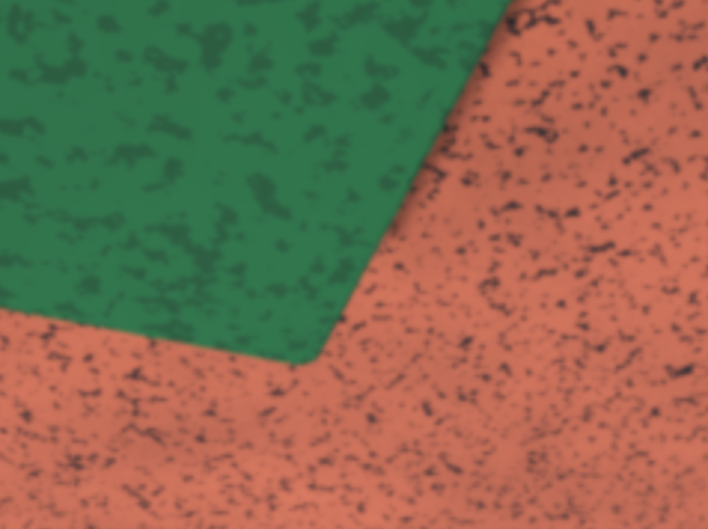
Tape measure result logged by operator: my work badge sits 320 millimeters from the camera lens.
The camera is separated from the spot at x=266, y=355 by 209 millimeters.
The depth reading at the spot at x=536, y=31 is 185 millimeters.
